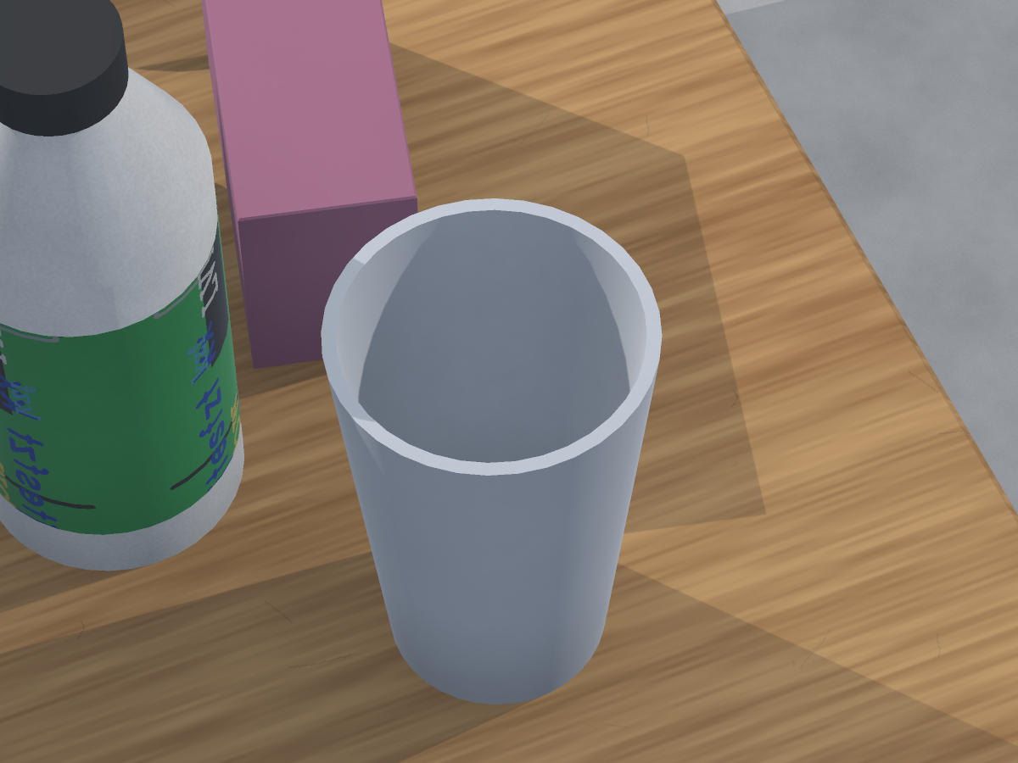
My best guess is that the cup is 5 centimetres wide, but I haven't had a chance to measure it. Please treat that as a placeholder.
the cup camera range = 88 centimetres
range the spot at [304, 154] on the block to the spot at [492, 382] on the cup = 7 centimetres
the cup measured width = 6 centimetres
